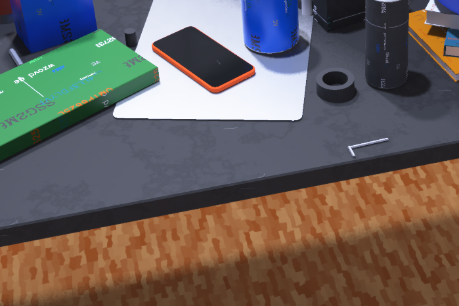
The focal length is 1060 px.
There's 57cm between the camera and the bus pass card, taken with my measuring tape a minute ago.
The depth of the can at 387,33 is 127cm.
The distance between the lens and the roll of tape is 129cm.
